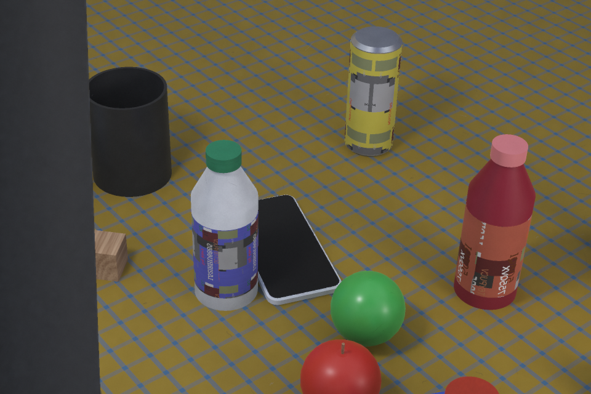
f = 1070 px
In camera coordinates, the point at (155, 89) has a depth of 43.2 in.
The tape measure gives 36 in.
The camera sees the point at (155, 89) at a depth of 36 in.
